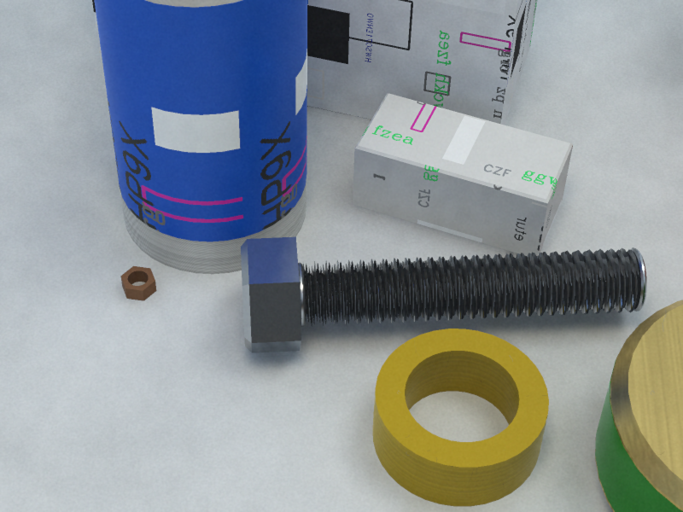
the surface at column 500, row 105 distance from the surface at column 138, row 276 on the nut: 5.3 inches
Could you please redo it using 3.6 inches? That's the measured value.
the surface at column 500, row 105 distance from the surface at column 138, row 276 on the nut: 3.6 inches
